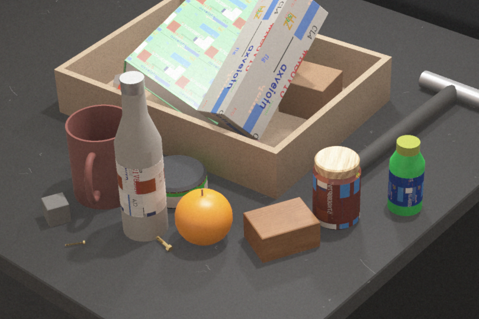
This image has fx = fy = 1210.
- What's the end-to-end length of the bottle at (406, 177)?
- about 0.11 m
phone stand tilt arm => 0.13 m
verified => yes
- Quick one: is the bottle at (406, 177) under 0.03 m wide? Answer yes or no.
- no
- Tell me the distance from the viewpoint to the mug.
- about 1.58 m
